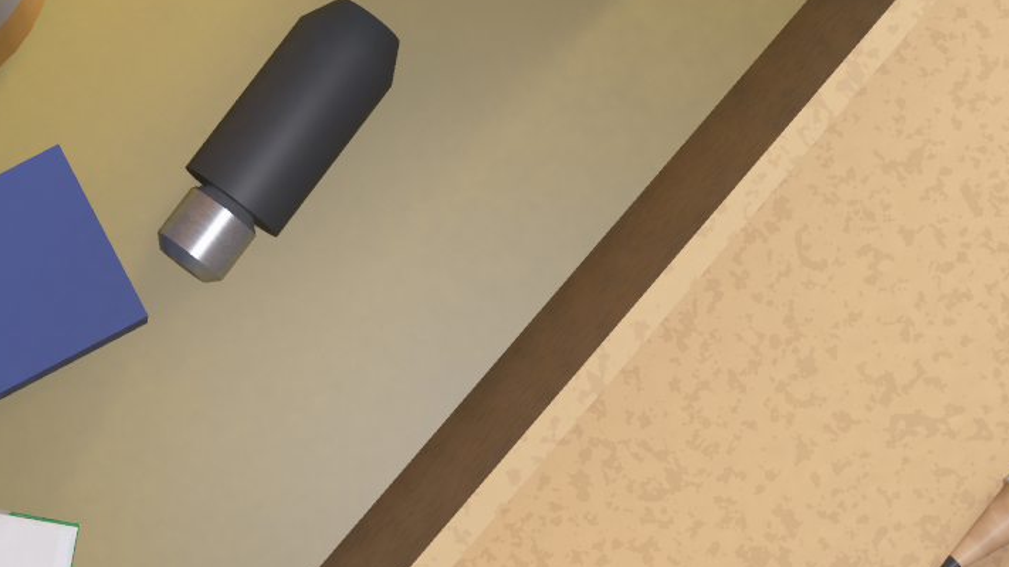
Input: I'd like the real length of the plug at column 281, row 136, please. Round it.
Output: 5 centimeters
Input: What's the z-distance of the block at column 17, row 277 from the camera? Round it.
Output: 48 centimeters
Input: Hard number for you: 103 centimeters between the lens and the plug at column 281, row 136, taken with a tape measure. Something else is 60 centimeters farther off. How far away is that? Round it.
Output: 163 centimeters
